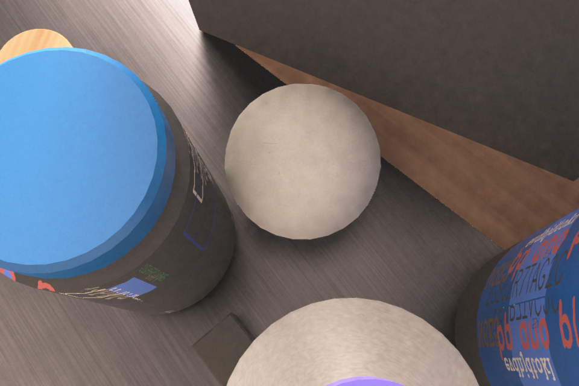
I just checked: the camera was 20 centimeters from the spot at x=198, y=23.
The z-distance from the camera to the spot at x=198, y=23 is 20 centimeters.
